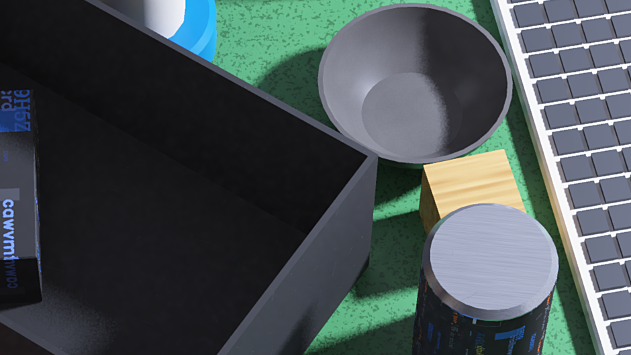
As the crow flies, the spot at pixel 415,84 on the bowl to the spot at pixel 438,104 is 0.02 metres.
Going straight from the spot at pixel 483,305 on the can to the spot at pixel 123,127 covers 0.29 metres.
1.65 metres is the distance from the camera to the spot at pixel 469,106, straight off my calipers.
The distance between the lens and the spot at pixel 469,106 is 1.65 metres.
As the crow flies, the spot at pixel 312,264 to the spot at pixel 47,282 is 0.18 metres.
